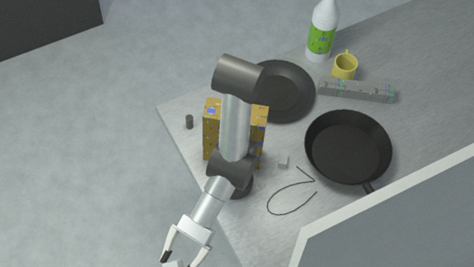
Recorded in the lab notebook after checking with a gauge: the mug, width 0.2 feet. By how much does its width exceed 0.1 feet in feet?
0.1 feet
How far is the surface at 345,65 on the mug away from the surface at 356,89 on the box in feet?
0.3 feet
